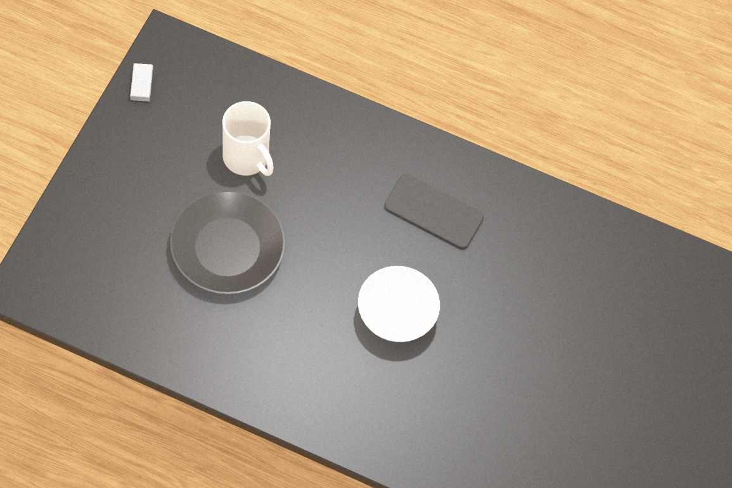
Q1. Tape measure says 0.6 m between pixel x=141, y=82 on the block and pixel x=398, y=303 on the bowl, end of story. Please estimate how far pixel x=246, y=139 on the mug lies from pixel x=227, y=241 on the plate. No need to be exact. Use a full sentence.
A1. Going straight from pixel x=246, y=139 on the mug to pixel x=227, y=241 on the plate covers 0.2 m.

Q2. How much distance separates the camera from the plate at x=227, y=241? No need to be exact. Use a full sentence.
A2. The plate at x=227, y=241 has a depth from the camera of 2.8 m.

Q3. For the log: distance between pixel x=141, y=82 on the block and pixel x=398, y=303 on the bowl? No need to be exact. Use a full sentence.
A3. The straight-line distance between pixel x=141, y=82 on the block and pixel x=398, y=303 on the bowl is 0.6 m.

